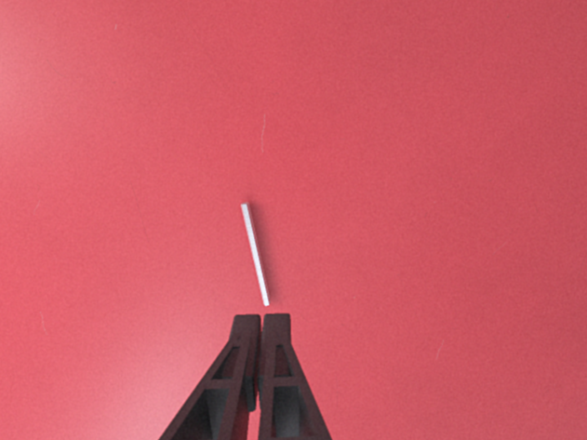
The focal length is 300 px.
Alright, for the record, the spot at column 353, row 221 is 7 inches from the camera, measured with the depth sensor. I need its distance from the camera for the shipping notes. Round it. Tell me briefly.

The z-distance from the camera to the spot at column 353, row 221 is 7 inches.

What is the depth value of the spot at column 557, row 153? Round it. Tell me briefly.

The range from the camera to the spot at column 557, row 153 is 6 inches.

